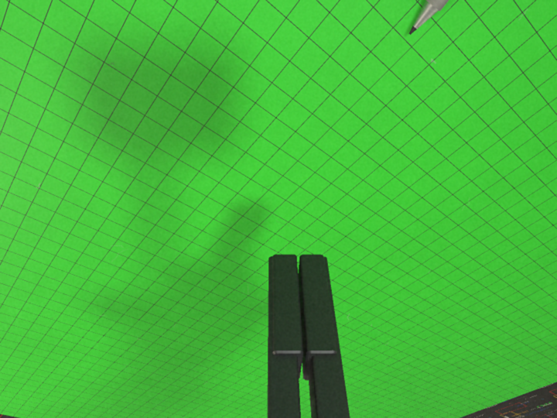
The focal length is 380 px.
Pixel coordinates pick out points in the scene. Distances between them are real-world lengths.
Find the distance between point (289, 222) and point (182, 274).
About 9.1 centimeters
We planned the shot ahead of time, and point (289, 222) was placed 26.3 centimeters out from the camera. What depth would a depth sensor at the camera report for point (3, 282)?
About 29.3 centimeters
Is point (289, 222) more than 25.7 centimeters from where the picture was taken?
Yes
